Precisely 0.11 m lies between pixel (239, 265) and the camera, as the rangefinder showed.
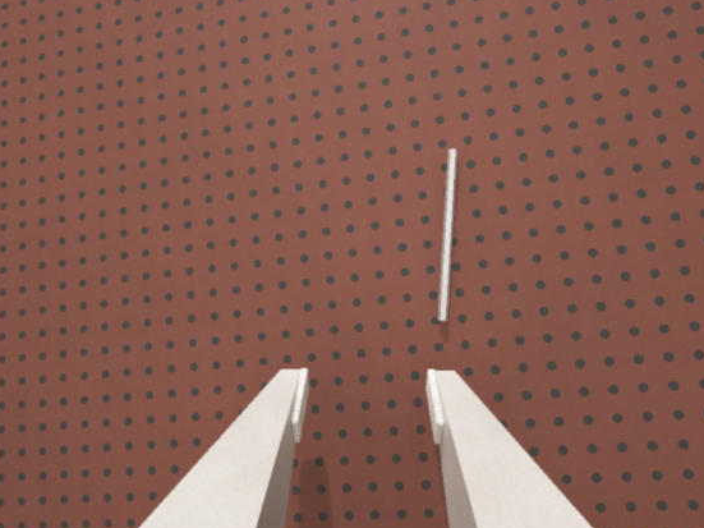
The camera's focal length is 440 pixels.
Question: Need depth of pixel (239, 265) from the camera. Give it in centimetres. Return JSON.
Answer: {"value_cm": 11}

